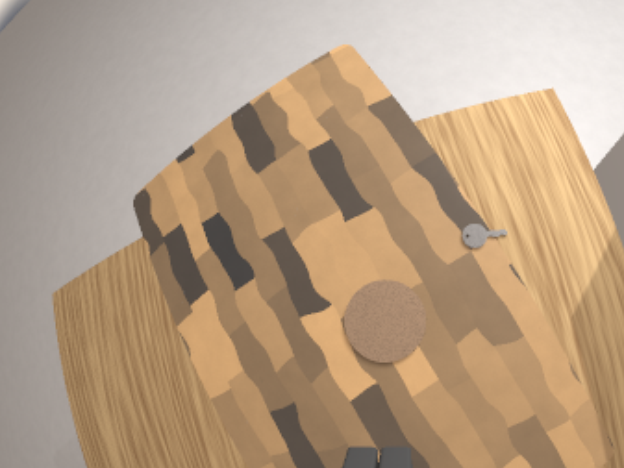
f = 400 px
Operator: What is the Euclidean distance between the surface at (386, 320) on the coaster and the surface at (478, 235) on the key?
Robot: 5.3 inches
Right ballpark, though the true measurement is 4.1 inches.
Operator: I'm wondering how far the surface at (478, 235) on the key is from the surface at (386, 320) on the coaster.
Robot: 4.1 inches
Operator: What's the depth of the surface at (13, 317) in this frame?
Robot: 57.6 inches
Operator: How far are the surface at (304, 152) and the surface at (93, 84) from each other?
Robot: 67.5 inches
